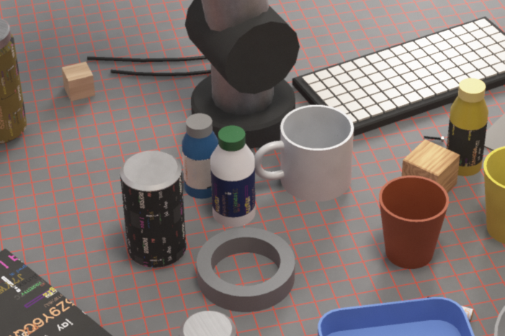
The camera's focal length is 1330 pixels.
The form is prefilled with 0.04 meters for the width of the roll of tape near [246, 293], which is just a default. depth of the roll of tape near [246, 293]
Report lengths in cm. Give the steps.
Physical size ≈ 10.5 cm
Edges: (197, 269), (294, 269)
Size in the image = 294 - 197 = 97 px
Depth = focal length · physical size / size in the image = 1330 · 10.5 / 97 = 144.0 cm
